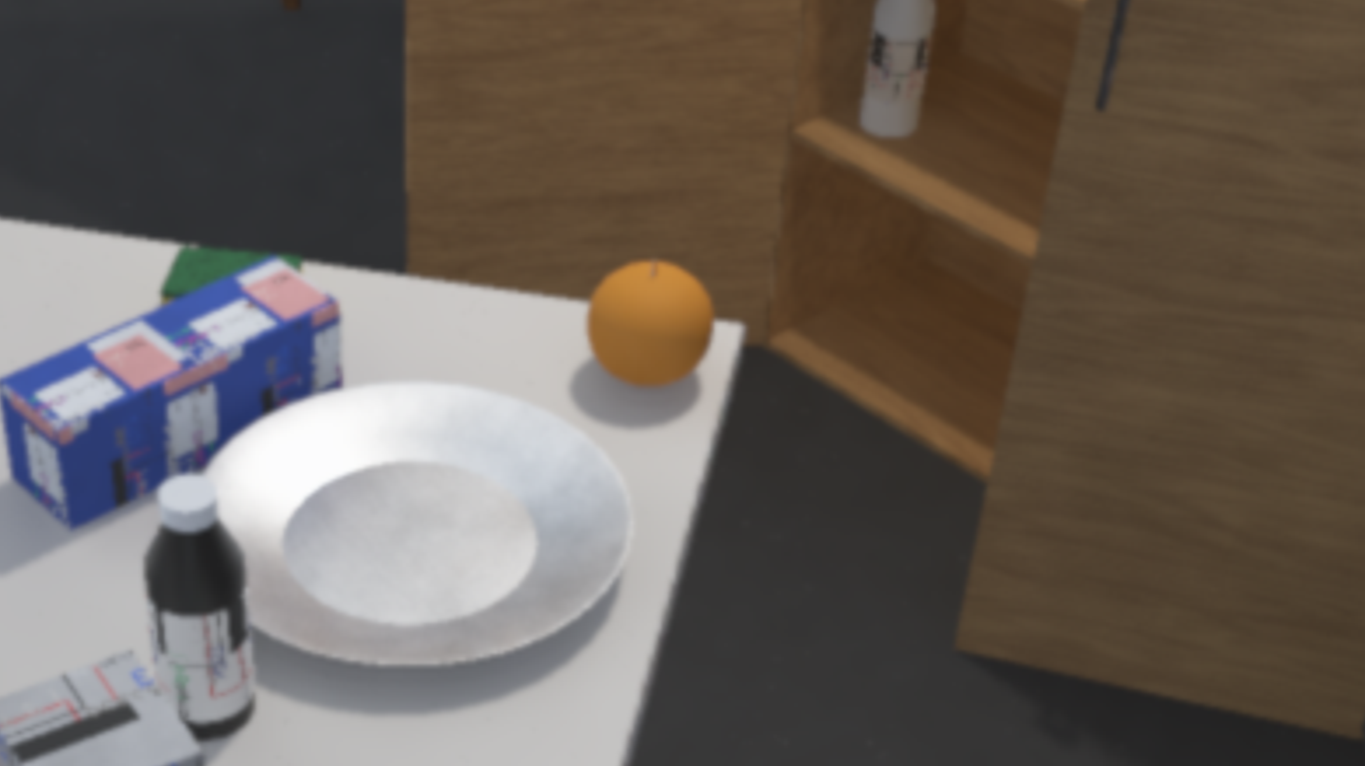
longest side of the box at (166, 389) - 0.224m
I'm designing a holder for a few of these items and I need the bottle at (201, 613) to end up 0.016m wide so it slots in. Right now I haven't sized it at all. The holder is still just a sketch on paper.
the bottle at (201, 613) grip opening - 0.051m
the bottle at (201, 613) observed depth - 1.173m
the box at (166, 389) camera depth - 1.361m
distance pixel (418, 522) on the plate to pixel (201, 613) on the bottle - 0.23m
